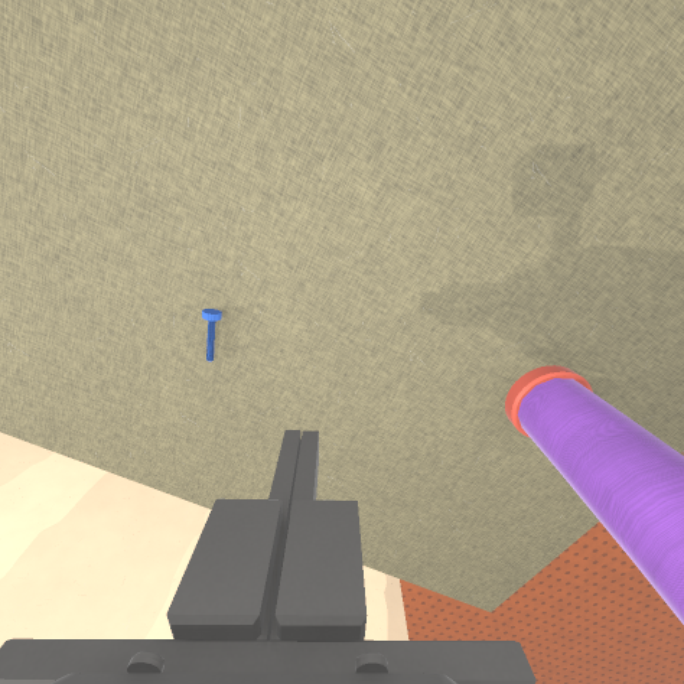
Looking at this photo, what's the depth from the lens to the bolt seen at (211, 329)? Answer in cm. 34.5 cm
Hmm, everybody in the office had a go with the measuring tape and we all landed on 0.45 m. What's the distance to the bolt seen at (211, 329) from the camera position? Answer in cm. 45 cm
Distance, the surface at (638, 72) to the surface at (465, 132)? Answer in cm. 18.3 cm
